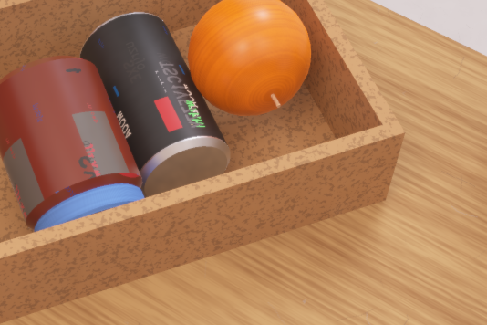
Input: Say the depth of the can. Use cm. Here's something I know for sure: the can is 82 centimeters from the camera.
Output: 82 centimeters
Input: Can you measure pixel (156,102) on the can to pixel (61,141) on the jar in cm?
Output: 8.1 centimeters
